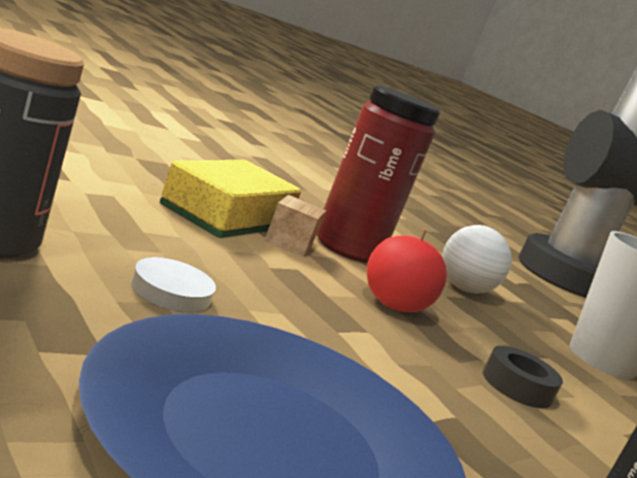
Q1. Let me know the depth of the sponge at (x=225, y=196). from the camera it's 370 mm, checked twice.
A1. 370 mm

